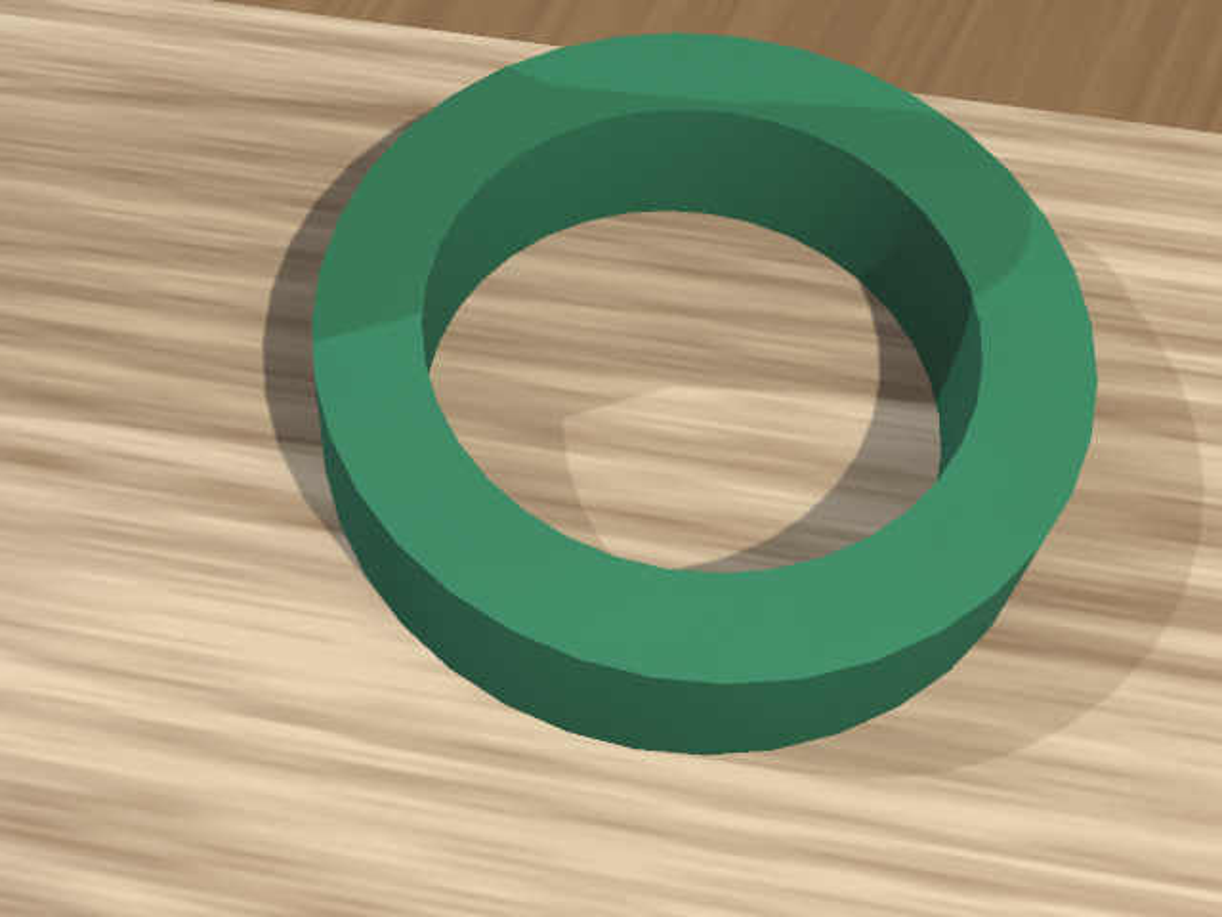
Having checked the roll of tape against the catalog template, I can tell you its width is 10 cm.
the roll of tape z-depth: 26 cm
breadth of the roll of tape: 10 cm
